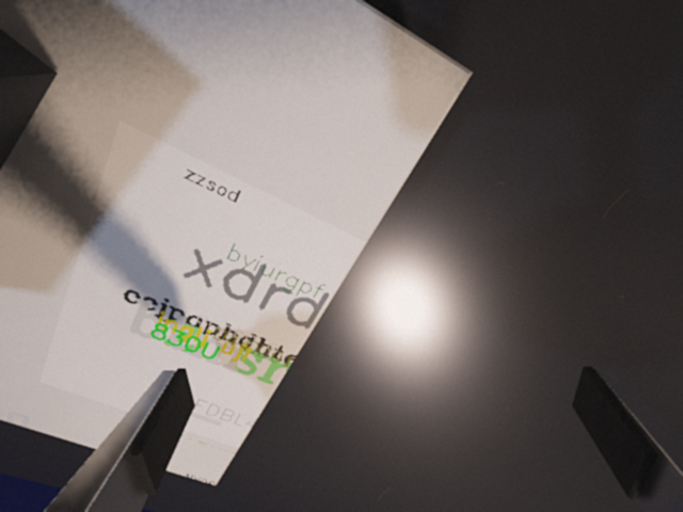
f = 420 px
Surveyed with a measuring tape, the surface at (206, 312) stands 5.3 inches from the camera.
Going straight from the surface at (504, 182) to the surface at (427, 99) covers 4.4 inches.
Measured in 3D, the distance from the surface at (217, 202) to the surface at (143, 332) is 2.1 inches.
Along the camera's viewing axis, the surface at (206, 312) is 5.3 inches out.
